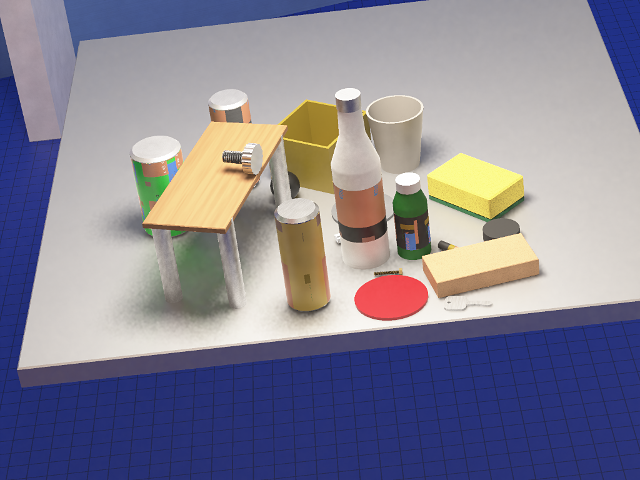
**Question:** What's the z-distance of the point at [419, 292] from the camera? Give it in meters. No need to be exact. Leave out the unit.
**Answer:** 2

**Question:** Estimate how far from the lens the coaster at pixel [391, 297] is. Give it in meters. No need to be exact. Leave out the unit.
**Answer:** 2

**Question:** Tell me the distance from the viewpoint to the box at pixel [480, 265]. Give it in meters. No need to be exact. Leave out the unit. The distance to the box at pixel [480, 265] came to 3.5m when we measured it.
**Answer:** 3.5

